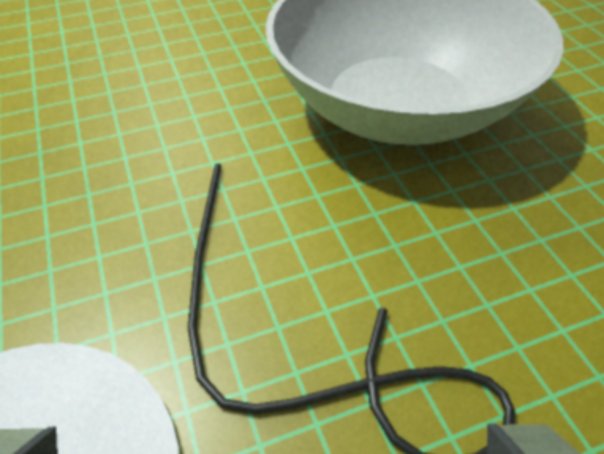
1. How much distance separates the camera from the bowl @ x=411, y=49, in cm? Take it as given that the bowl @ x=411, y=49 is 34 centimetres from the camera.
34 centimetres.
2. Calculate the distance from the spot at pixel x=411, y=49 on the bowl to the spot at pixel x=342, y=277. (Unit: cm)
About 18.4 centimetres.
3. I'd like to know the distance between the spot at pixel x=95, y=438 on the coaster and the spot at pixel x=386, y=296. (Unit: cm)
About 12.8 centimetres.
